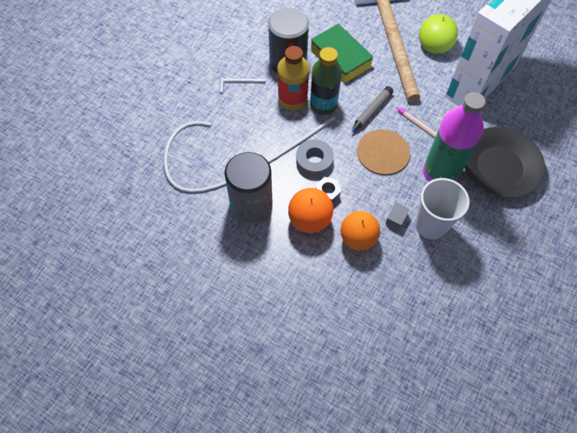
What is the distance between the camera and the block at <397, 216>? The distance from the camera to the block at <397, 216> is 37.6 inches.
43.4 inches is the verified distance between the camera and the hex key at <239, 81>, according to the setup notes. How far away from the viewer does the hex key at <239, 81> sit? The camera depth at the hex key at <239, 81> is 43.4 inches.
